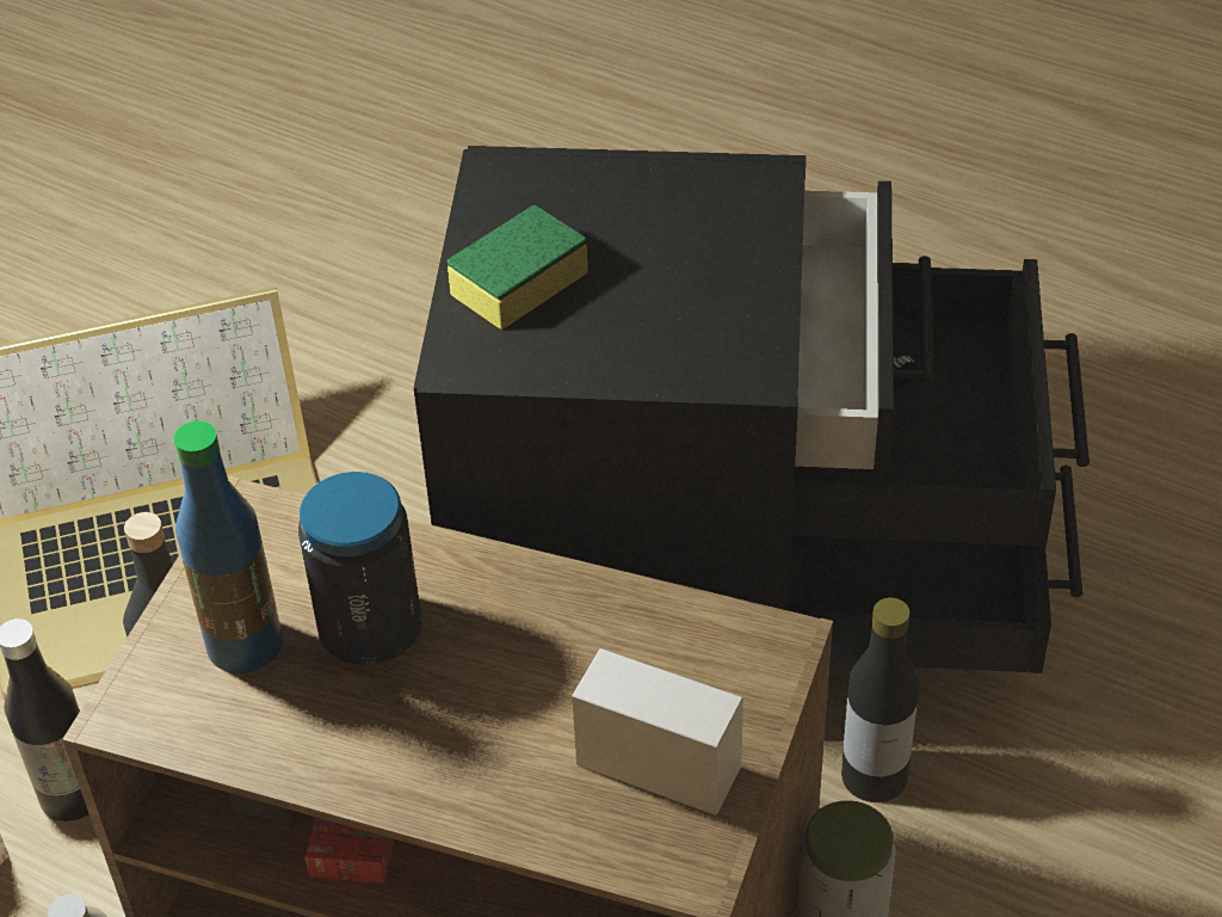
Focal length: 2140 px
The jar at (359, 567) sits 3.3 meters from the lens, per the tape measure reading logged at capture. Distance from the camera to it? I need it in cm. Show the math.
Depth ≈ 330.0 cm (given)
Answer: 330.0 cm
